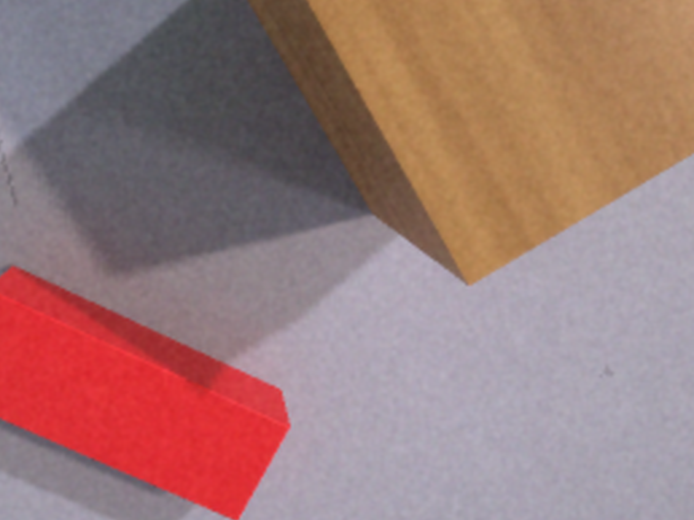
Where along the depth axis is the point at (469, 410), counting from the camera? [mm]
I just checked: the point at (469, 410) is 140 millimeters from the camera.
140

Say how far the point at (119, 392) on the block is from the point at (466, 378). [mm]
63

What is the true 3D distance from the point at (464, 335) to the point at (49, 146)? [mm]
80

